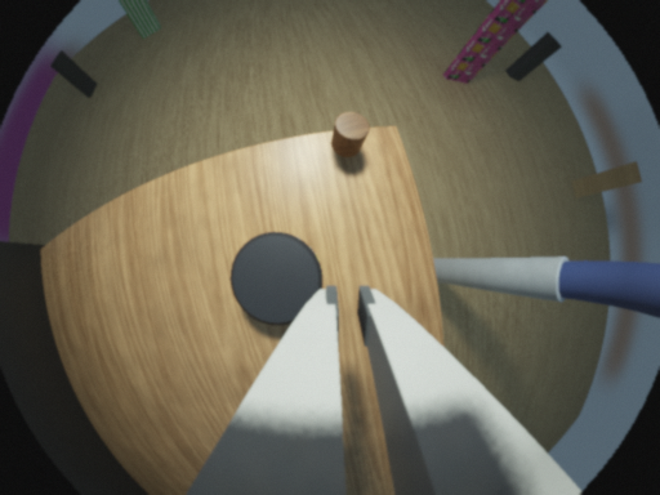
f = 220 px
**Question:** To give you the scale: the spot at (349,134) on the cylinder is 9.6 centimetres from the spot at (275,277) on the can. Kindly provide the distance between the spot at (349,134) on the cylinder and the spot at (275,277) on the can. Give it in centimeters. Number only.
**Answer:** 9.6

